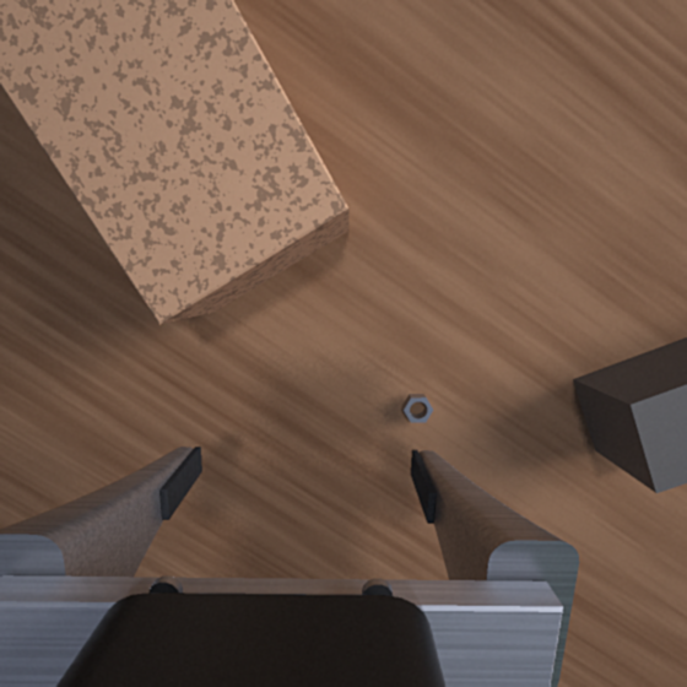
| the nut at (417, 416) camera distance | 19 cm. |
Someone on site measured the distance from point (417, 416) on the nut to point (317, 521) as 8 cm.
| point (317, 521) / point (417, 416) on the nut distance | 8 cm. |
